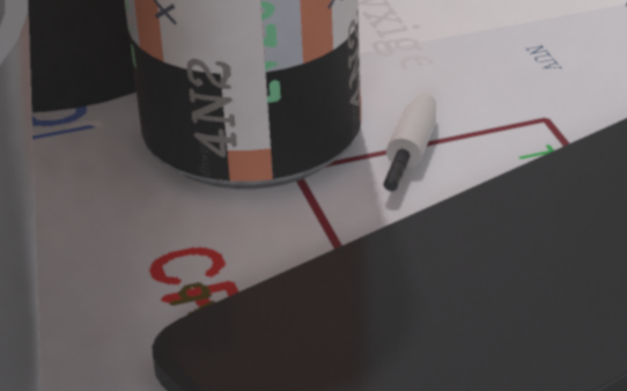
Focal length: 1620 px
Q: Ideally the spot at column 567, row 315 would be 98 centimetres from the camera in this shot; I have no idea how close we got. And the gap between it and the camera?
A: It's roughly 32.6 centimetres from the lens.
